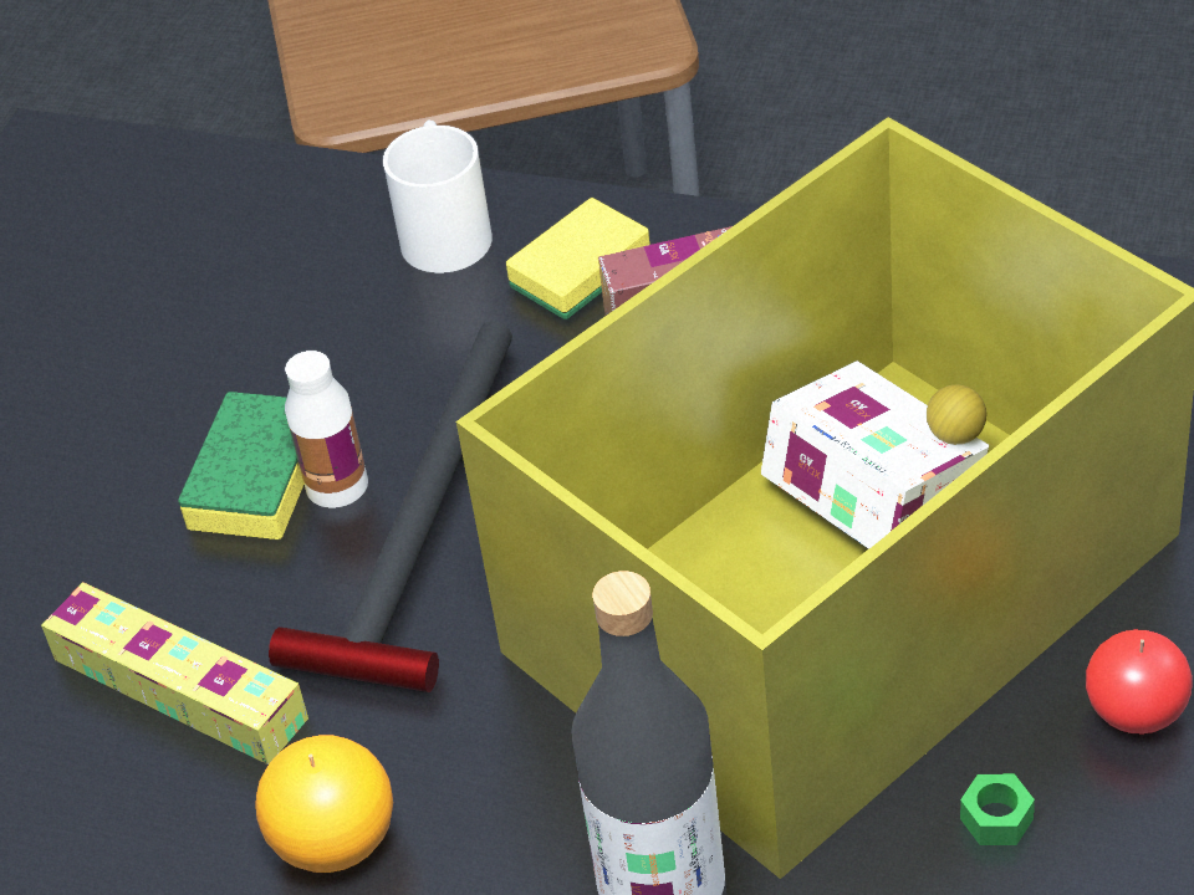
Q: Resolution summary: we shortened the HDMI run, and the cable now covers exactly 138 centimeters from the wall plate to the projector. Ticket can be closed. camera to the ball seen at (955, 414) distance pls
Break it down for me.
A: True span ≈ 3.9 cm
Opposite edges: (925, 414), (985, 414)
Apparent span = 985 - 925 = 60 px
Focal length ≈ 2560 px
Depth = focal length * true span / apparent span = 2560 * 3.9 / 60 = 166.4 cm
